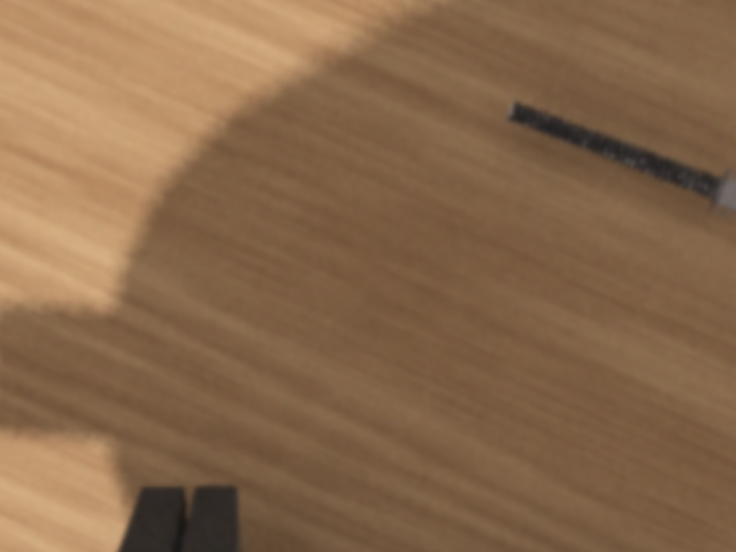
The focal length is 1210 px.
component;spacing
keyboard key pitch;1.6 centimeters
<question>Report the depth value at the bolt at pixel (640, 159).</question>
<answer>About 13 centimeters</answer>
